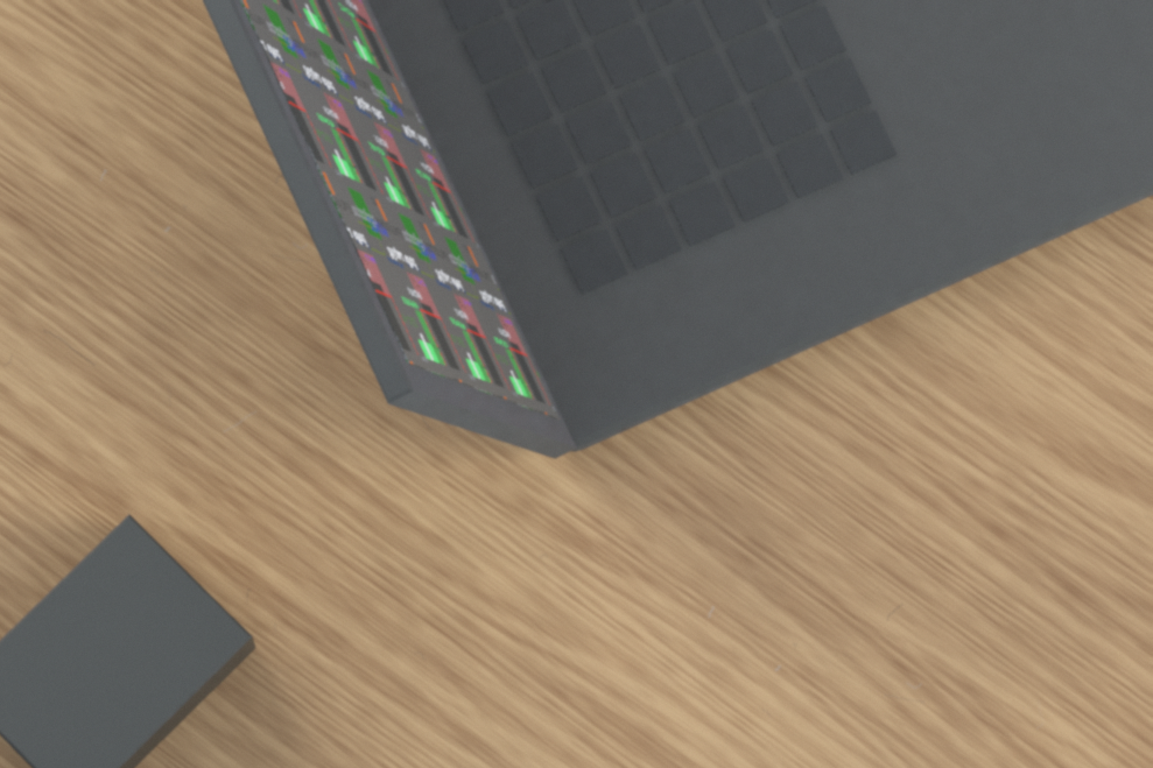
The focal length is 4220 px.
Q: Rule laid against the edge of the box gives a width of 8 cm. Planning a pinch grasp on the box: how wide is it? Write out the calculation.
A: Actual span = 8.0 cm (your figure)
So the width is 8.0 cm.
